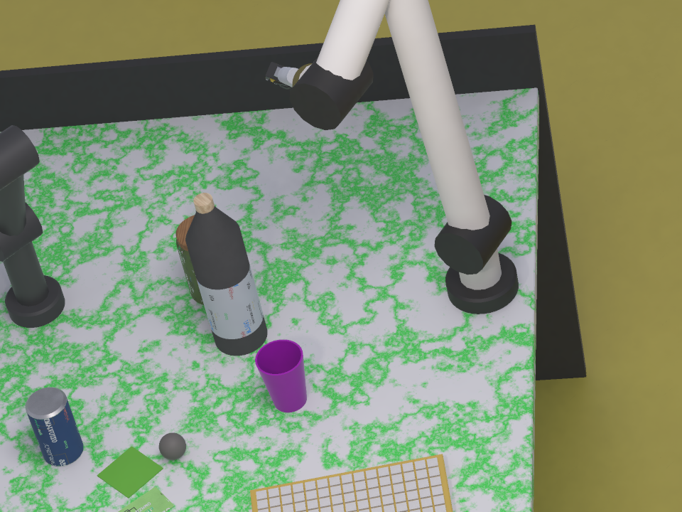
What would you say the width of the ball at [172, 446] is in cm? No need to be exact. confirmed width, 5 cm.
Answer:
Based on your figure, 5 cm.
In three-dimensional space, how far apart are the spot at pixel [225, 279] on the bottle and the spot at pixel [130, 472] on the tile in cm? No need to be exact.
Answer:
It comes to 41 cm.
